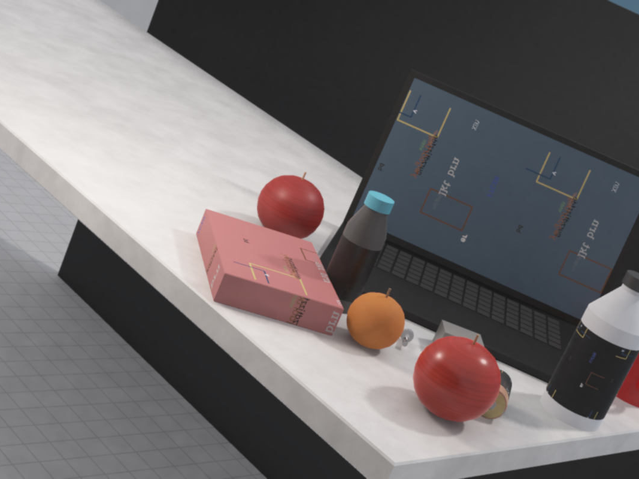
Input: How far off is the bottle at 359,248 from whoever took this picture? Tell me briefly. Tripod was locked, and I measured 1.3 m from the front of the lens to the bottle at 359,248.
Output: Along the camera's viewing axis, the bottle at 359,248 is 1.3 m out.
